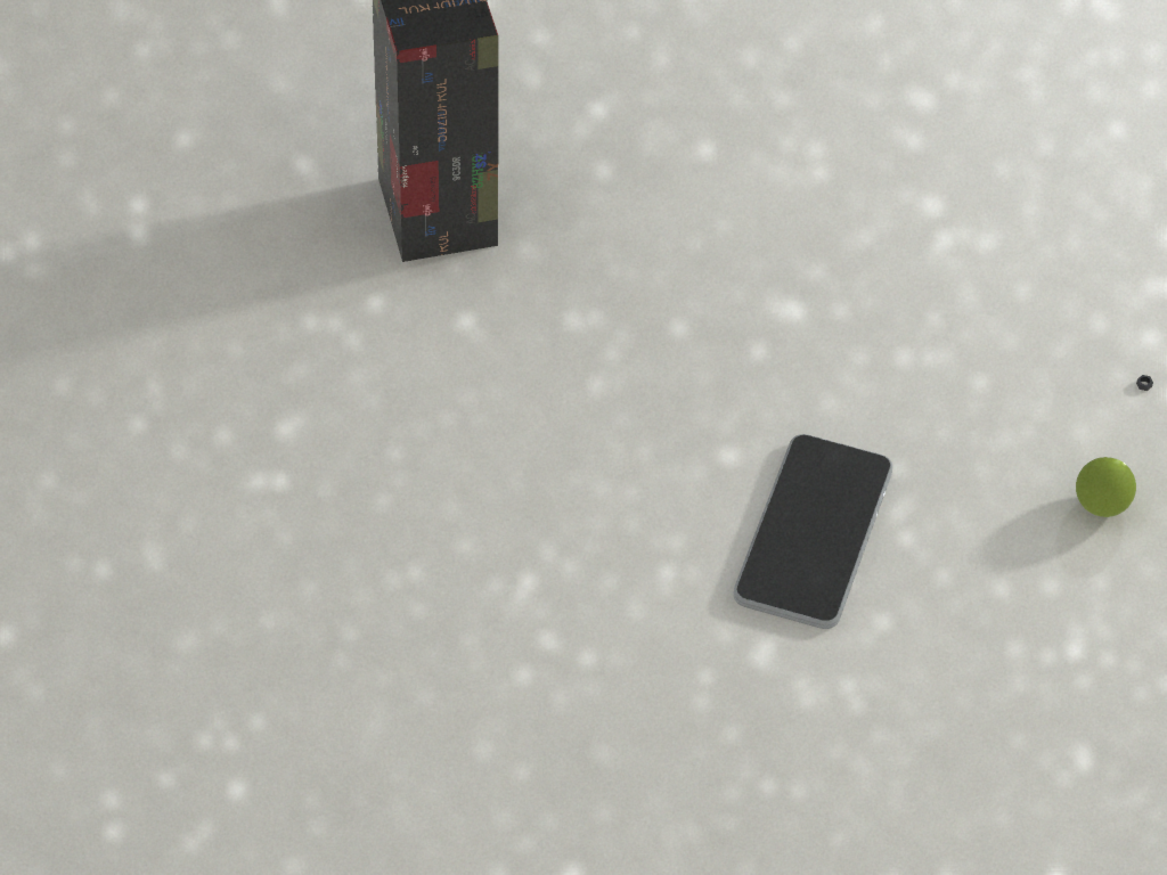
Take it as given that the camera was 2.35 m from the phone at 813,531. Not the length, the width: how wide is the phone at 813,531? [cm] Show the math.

Depth = 235.0 cm (from the question)
Endpoints: (763, 513), (864, 549)
Size in the image = sqrt((864 - 763)^2 + (549 - 513)^2) = 107 px
Focal length: about 3570 px
Physical size = depth * size in the image / focal length = 235.0 * 107 / 3570 = 7.0 cm
